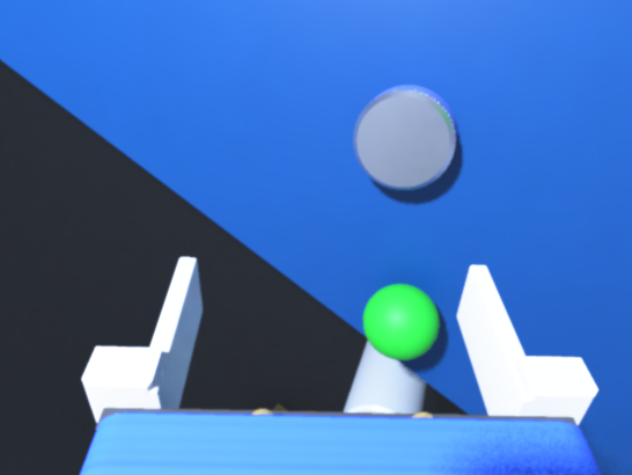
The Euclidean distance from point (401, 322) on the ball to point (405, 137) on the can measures 163 mm.
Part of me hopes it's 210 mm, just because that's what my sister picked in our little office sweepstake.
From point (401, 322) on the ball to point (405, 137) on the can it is 163 mm.
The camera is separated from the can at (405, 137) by 427 mm.
